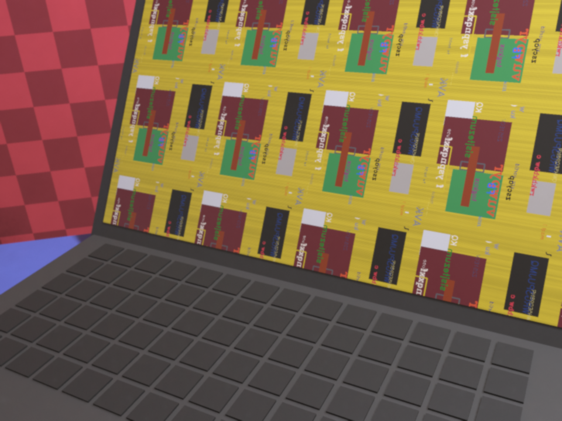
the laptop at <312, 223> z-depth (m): 0.327
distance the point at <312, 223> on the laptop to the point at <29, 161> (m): 0.409
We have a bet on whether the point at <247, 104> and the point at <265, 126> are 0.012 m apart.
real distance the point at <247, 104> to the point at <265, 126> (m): 0.019
